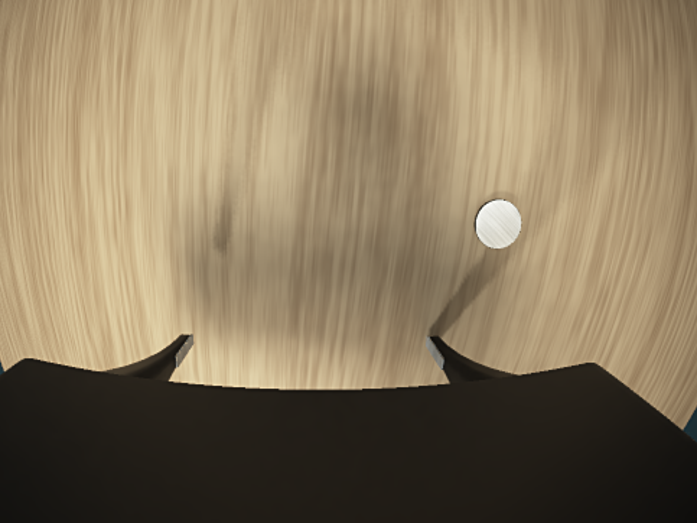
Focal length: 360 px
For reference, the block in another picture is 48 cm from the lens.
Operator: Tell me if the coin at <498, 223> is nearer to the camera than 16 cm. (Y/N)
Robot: Y
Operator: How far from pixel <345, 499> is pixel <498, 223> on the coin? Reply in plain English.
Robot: A string stretched from pixel <498, 223> on the coin to pixel <345, 499> would measure 11 cm.
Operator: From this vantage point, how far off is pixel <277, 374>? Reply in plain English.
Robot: Along the camera's viewing axis, pixel <277, 374> is 15.9 cm out.
